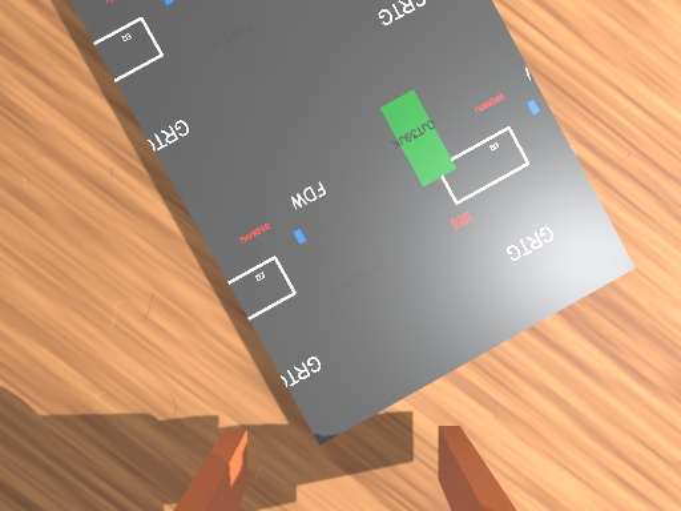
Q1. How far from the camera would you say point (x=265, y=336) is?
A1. around 16.5 centimetres

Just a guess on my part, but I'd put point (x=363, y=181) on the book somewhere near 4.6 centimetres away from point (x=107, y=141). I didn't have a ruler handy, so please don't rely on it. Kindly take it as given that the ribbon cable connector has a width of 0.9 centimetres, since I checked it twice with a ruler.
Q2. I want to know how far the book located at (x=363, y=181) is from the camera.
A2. around 16.5 centimetres

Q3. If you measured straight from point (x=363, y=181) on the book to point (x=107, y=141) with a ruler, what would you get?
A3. around 10 centimetres

